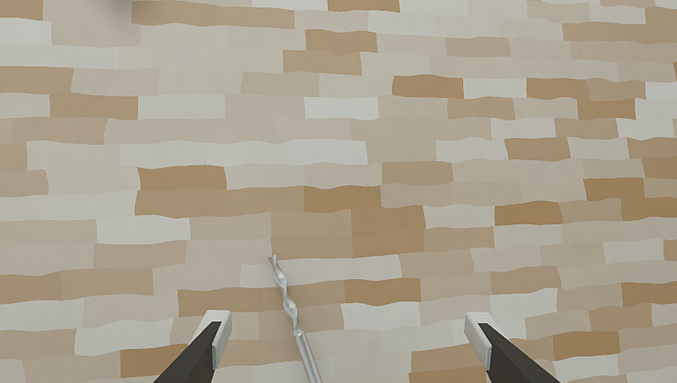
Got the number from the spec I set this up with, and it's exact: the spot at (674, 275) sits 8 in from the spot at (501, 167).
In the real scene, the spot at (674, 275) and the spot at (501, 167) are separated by 8 in, point to point.
